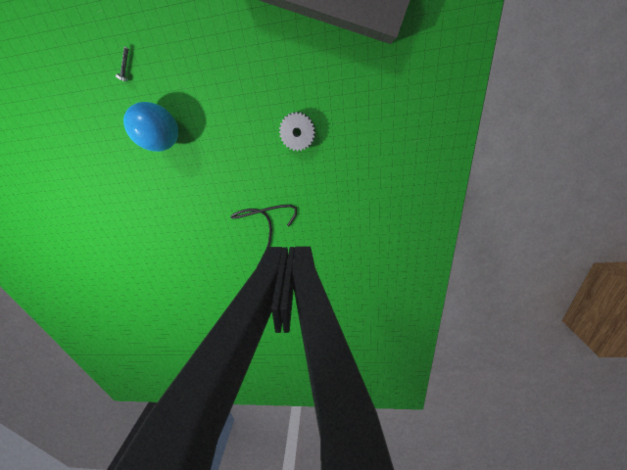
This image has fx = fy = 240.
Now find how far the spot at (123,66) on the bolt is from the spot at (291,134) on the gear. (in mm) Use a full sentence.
A string stretched from the spot at (291,134) on the gear to the spot at (123,66) on the bolt would measure 215mm.
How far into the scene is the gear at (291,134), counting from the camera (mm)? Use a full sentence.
The camera is separated from the gear at (291,134) by 301mm.
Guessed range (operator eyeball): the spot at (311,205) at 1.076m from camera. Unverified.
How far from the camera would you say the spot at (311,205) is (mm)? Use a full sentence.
The range from the camera to the spot at (311,205) is 364mm.
